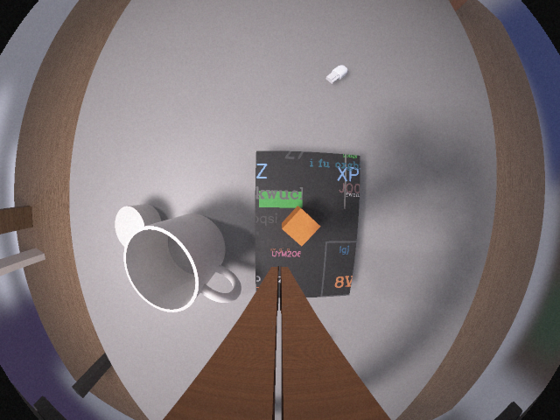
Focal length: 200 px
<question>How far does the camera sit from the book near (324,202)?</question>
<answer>The book near (324,202) has a depth from the camera of 21.4cm.</answer>
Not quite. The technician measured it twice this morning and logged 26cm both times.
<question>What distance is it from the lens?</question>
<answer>The distance between the lens and the book near (324,202) is 26cm.</answer>
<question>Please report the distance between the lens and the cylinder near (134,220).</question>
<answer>Measured from the camera, the cylinder near (134,220) is 24.6cm away.</answer>
